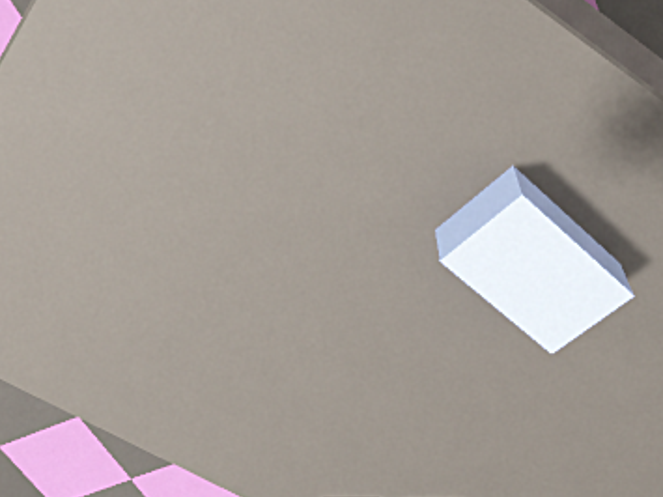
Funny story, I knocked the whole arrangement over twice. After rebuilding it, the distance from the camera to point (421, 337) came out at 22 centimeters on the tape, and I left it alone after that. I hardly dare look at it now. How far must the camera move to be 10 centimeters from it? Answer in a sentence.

It works out to 12 centimeters.

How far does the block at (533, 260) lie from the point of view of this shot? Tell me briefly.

Depth: 19.4 centimeters.

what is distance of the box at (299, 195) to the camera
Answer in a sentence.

It's 19.9 centimeters away.

